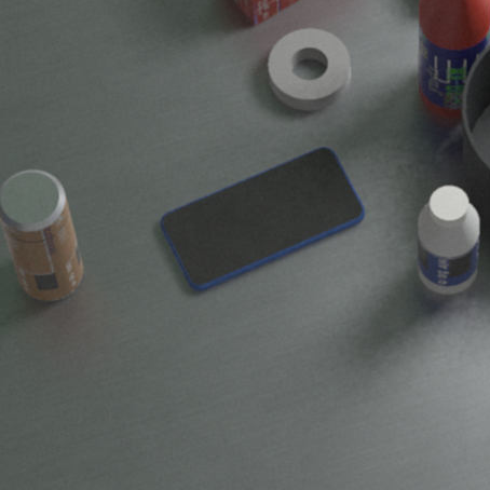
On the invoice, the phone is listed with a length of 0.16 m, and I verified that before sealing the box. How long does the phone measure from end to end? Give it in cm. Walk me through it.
Actual size = 16.0 cm (from the question)
No estimate is needed, so the answer is 16.0 cm.
